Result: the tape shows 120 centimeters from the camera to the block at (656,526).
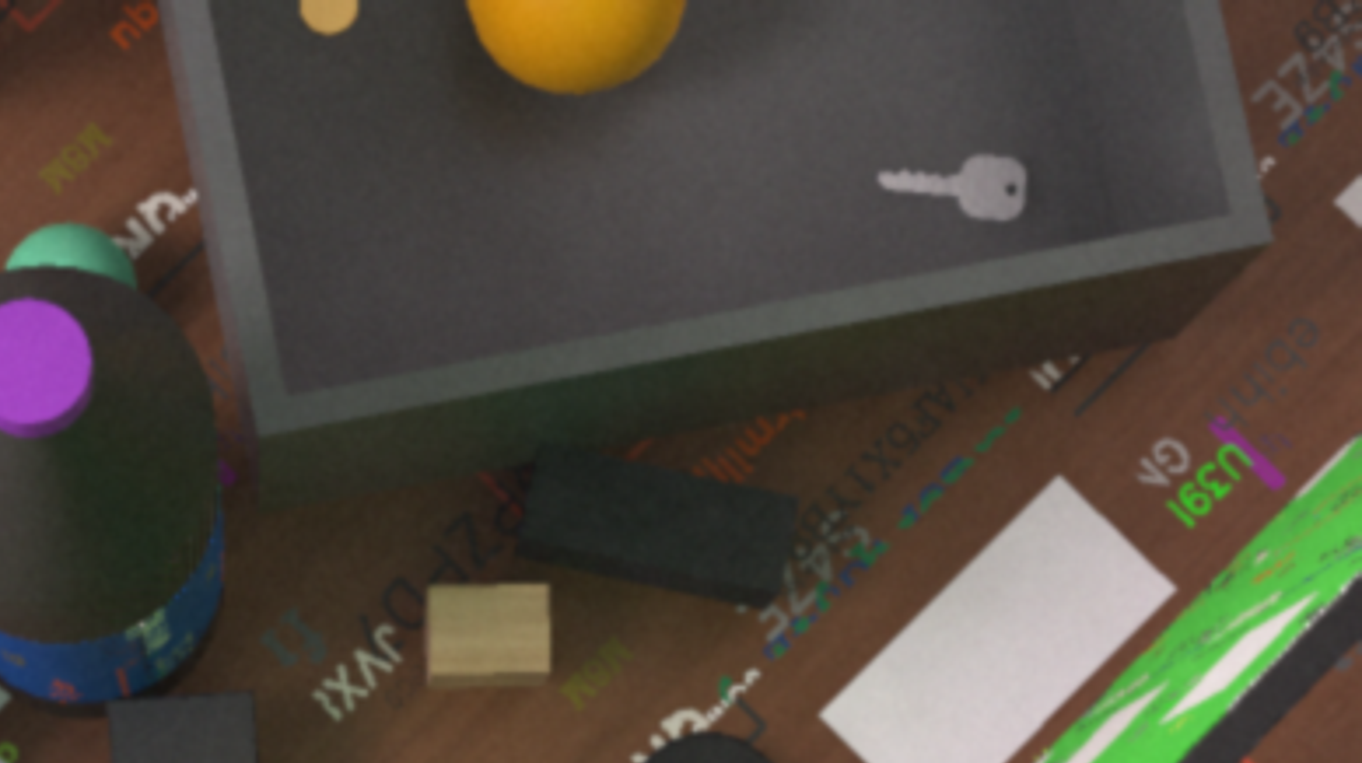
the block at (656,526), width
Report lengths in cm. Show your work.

Depth = 120.0 cm (as stated)
Edges: (645, 581), (668, 471)
Size in pixels = √((668 - 645)² + (581 - 471)²) = 112 px
Focal length ≈ 3770 px
True size = depth · size in pixels / focal length = 120.0 · 112 / 3770 = 3.6 cm
